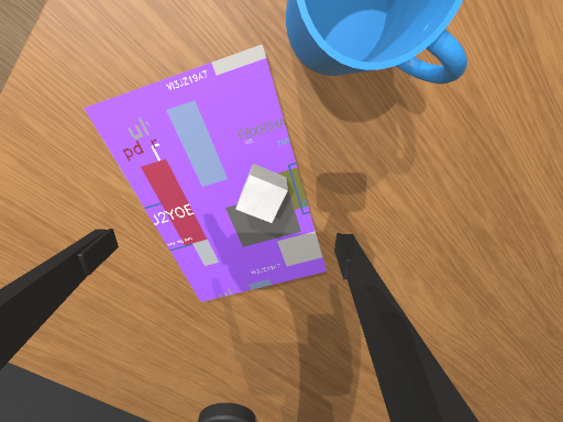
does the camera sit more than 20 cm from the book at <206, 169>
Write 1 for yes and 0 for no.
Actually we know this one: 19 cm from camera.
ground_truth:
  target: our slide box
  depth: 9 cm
0

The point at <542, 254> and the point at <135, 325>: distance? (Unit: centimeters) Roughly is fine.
42 cm

